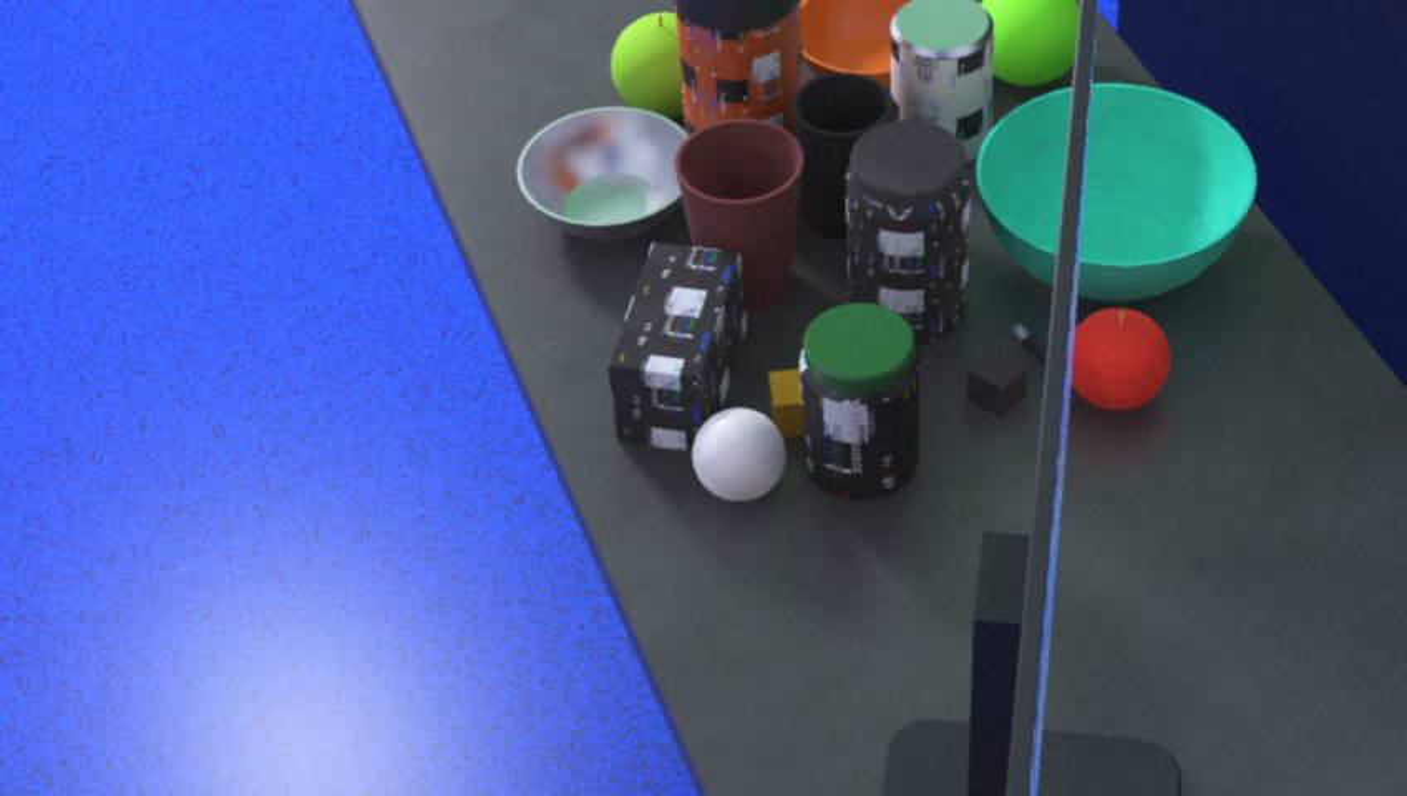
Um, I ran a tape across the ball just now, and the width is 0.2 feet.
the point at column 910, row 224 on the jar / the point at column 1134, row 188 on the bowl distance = 0.9 feet
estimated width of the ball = 0.2 feet
